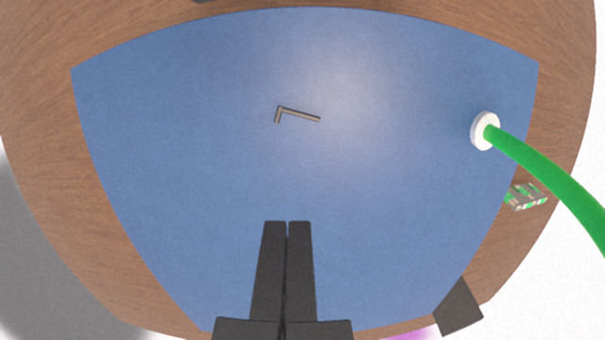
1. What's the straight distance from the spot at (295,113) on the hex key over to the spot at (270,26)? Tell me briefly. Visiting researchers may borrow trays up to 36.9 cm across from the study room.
My estimate is 15.1 cm.
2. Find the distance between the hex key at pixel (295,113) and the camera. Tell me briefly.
I'd say 36.4 cm.
